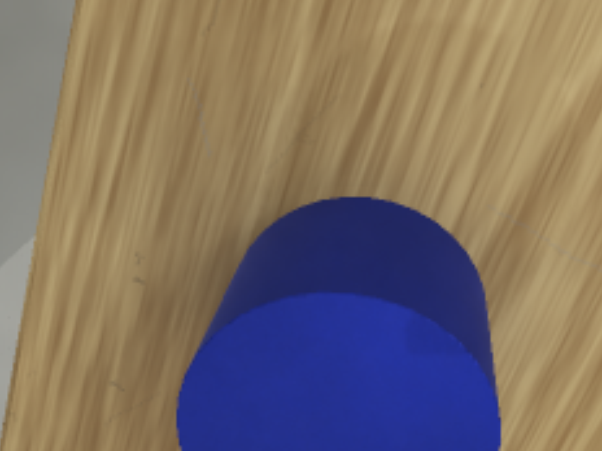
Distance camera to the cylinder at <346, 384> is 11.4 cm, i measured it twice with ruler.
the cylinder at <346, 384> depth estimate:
11.4 cm
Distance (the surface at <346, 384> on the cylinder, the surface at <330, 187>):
4 cm
